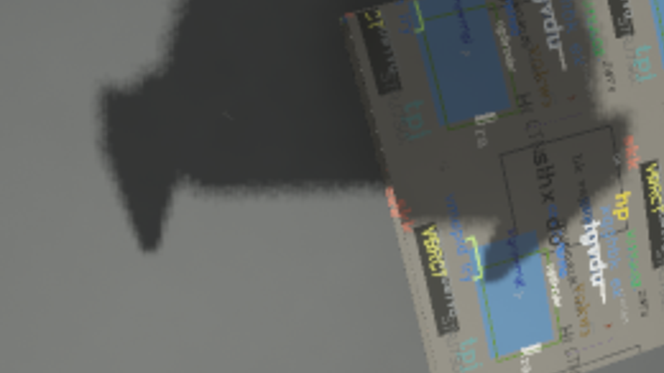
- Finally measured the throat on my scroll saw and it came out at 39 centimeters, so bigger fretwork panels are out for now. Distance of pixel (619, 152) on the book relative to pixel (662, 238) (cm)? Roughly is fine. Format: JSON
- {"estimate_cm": 3}
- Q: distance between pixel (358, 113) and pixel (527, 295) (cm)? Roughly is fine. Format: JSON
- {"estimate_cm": 7}
